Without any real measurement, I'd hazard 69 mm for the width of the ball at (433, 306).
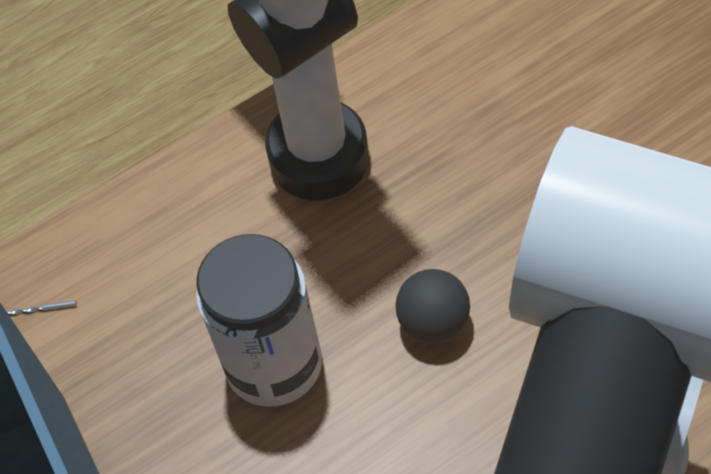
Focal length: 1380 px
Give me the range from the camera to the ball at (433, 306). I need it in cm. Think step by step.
Physical size ≈ 5.5 cm
Opposite edges: (396, 306), (470, 306)
Apparent size = 470 − 396 = 74 px
Distance from the camera = focal length × physical size / apparent size = 1380 × 5.5 / 74 = 102.6 cm
